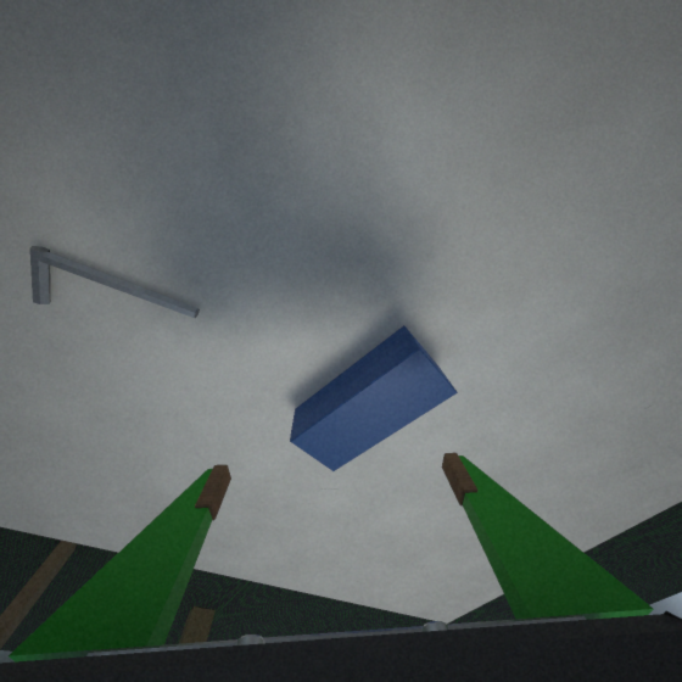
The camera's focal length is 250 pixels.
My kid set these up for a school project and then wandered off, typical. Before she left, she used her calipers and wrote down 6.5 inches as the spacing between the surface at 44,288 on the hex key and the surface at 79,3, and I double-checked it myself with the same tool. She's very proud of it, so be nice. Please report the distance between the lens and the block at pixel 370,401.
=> 7.9 inches.
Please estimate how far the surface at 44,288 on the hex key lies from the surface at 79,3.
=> 6.5 inches.
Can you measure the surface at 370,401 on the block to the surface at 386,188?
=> 6 inches.
